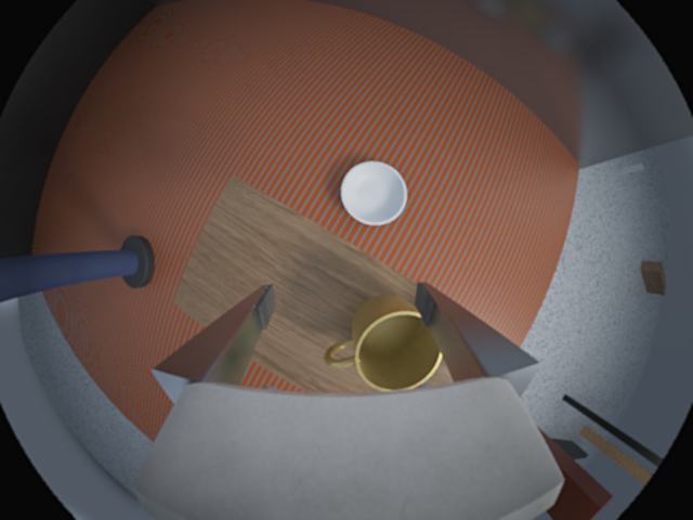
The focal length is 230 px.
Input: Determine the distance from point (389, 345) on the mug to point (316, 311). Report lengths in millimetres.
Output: 109 mm
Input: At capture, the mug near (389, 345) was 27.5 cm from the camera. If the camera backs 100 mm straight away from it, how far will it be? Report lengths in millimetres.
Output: 375 mm
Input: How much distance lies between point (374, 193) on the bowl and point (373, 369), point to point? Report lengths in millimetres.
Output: 201 mm
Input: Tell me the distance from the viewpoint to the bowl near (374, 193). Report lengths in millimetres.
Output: 267 mm
